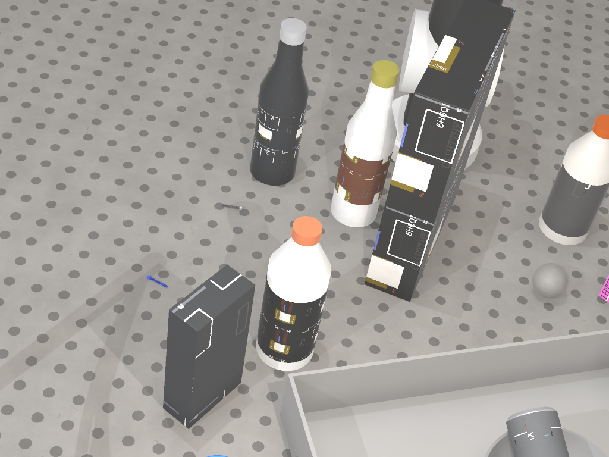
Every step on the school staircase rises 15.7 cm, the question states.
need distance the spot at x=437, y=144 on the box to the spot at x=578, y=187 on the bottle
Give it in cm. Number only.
28.7

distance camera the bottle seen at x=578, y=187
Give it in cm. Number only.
133.9

